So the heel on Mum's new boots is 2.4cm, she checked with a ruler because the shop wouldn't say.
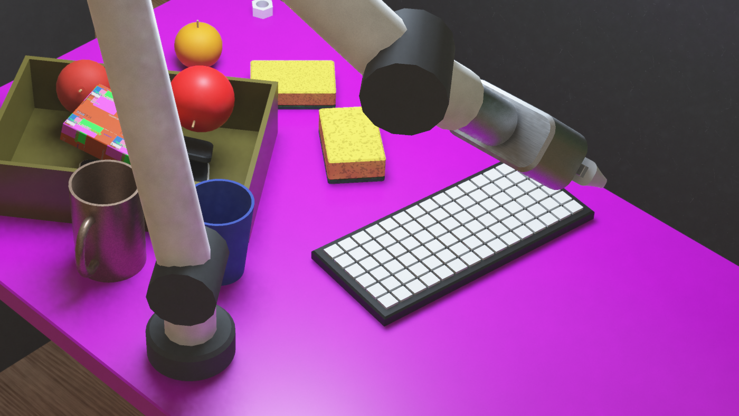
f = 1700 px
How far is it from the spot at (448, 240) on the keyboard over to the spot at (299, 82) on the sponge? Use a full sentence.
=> The Euclidean distance from the spot at (448, 240) on the keyboard to the spot at (299, 82) on the sponge measures 32cm.
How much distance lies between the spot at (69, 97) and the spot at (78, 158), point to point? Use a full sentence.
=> The Euclidean distance from the spot at (69, 97) to the spot at (78, 158) measures 7cm.
